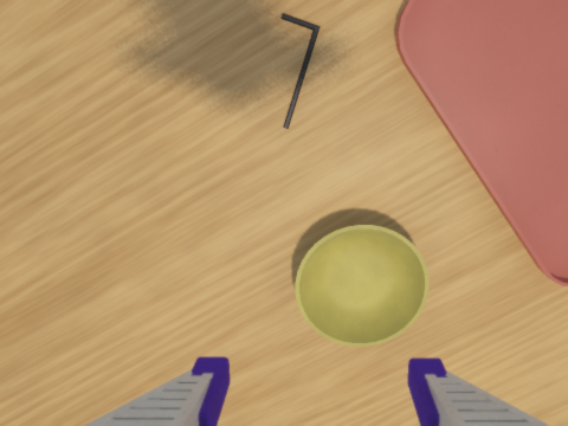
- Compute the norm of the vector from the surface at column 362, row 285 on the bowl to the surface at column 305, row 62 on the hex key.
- It comes to 17.3 cm.
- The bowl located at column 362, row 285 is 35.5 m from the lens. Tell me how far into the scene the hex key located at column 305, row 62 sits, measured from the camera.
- Somewhere near 30.9 cm.
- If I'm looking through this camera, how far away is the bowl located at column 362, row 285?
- About 35.5 cm, going by the photo. Is 35.5 m a typo?
